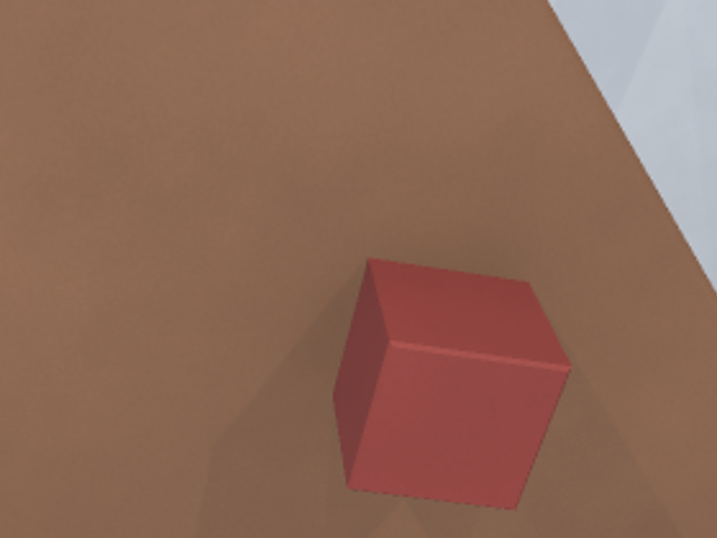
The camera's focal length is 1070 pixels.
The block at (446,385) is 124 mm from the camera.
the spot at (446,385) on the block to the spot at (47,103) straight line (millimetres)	57
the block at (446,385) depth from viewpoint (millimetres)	124
